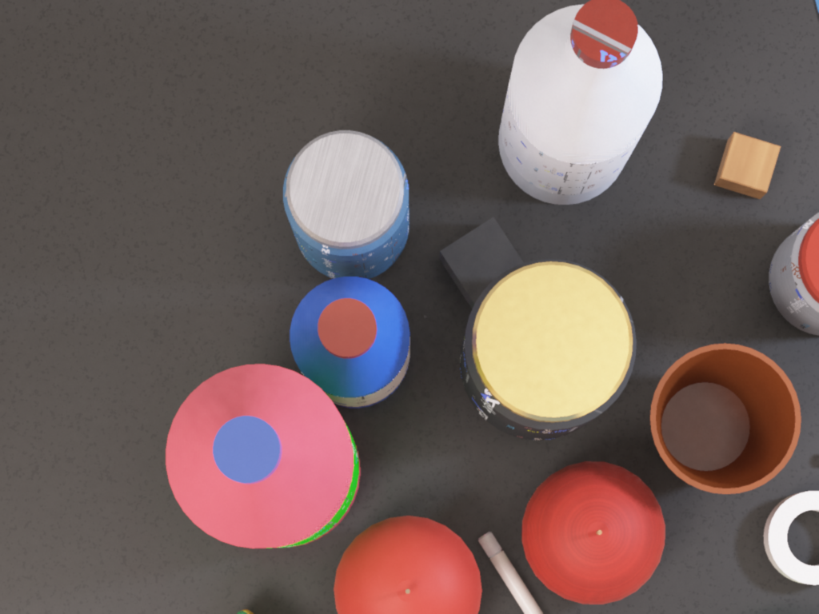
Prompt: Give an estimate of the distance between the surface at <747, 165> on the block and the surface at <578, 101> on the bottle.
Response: ~0.227 meters

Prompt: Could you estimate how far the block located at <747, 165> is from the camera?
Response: ~1.357 meters

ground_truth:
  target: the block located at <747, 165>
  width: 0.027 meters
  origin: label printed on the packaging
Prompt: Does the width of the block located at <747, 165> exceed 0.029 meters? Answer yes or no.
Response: no

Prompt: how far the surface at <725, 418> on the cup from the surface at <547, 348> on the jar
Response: ~0.169 meters

